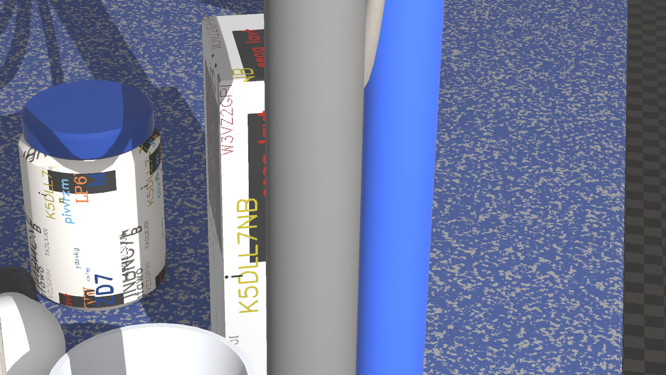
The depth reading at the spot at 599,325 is 77.2 cm.
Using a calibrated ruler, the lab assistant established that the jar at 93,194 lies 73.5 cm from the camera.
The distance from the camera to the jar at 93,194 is 73.5 cm.
